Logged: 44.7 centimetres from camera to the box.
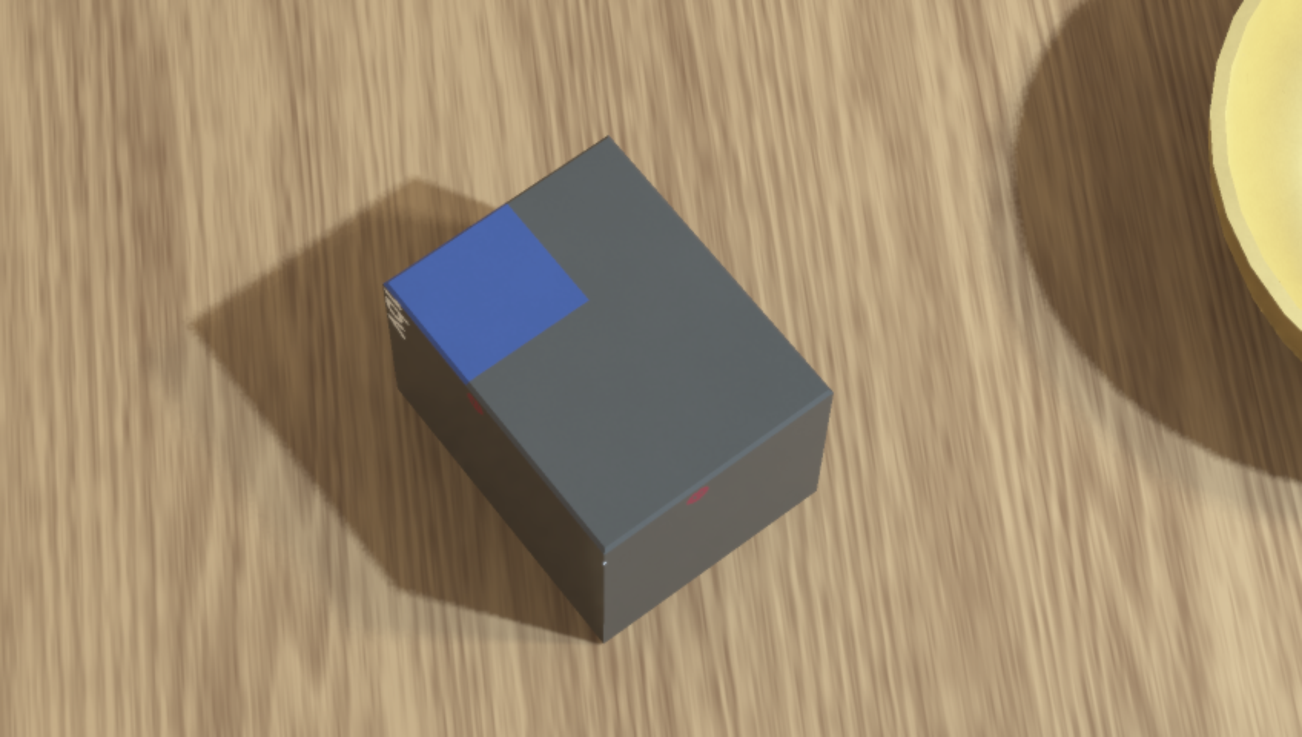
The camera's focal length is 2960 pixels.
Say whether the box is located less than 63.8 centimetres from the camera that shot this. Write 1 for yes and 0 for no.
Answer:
1
